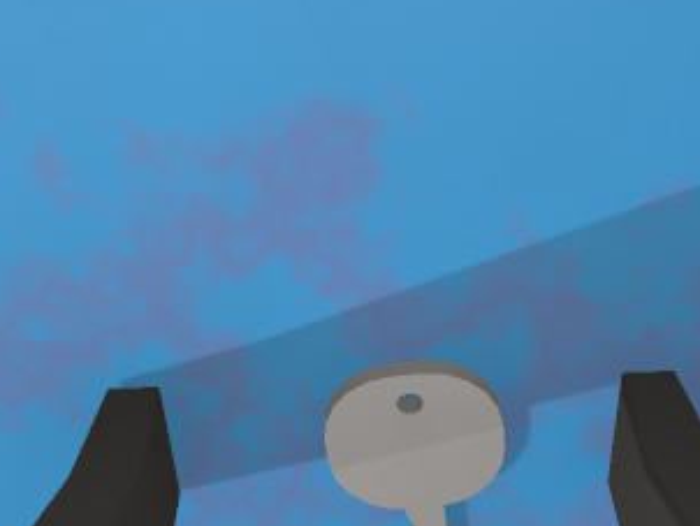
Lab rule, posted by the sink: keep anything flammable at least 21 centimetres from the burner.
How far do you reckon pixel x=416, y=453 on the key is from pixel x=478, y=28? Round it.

7 centimetres.

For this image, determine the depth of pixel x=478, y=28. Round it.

14 centimetres.

